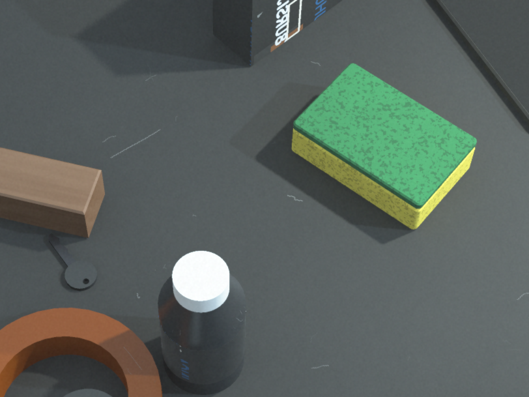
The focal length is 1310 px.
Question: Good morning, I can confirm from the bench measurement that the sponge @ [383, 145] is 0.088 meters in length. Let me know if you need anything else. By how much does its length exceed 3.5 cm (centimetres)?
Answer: 5.3

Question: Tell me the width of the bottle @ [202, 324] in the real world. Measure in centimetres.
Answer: 4

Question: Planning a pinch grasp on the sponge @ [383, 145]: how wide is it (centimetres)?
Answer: 6

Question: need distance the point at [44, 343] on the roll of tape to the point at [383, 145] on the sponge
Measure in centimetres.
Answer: 20.8

